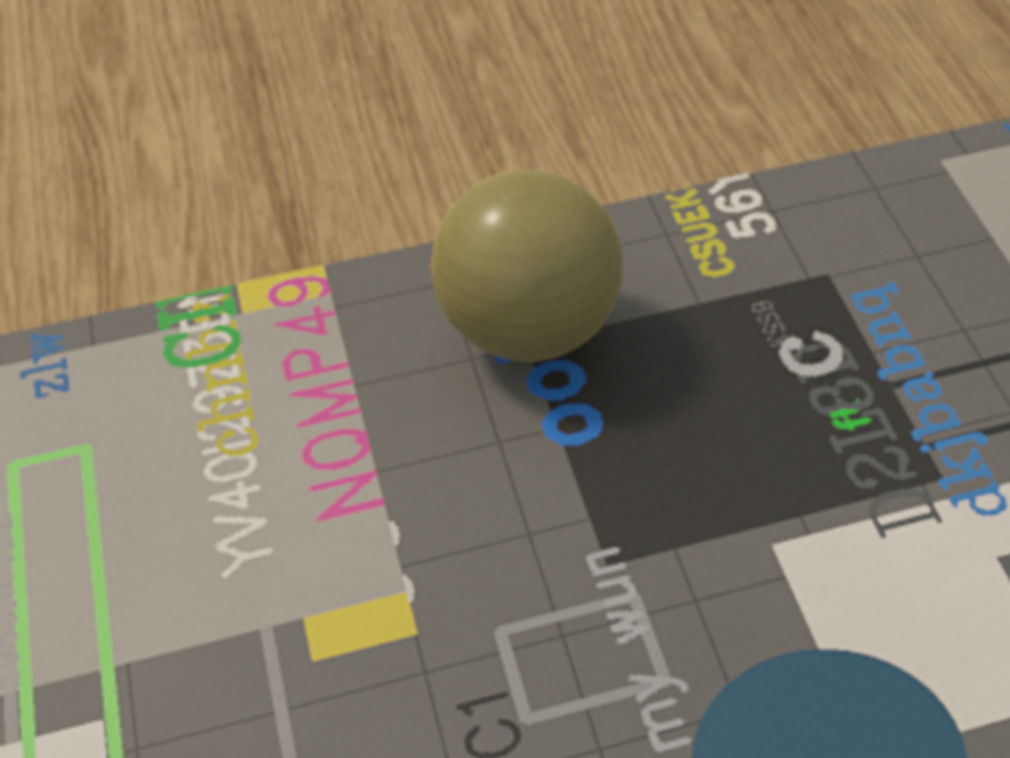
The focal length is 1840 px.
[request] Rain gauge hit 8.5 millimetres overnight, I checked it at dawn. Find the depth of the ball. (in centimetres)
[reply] 38.9
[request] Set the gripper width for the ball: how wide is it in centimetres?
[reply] 4.1
